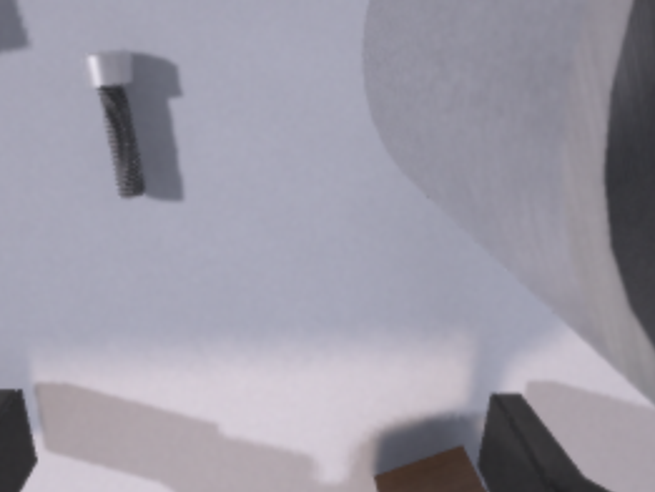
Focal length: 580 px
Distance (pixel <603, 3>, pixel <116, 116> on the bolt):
9.1 centimetres
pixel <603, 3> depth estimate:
4.1 centimetres
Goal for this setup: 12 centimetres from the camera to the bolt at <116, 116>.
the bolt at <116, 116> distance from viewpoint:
11 centimetres
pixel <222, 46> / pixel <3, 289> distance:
7.2 centimetres
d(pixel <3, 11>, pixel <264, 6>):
4.9 centimetres
